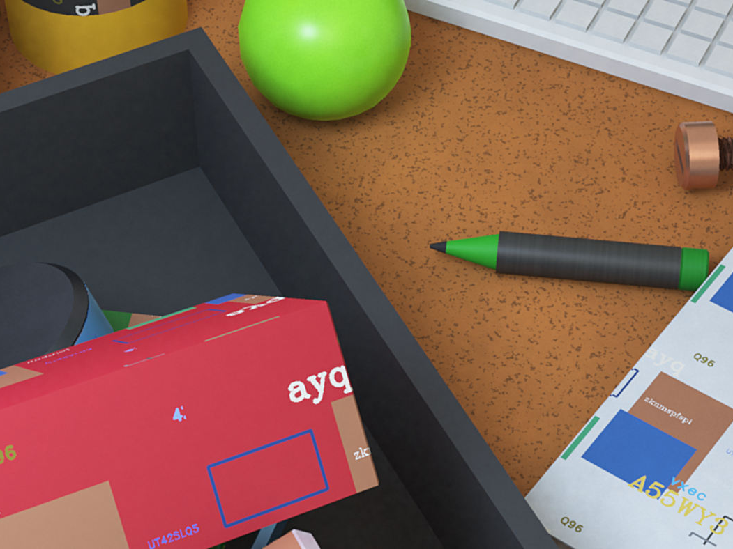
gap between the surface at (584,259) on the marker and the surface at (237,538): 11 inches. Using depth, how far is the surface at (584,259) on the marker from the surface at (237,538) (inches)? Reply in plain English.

It comes to 11 inches.

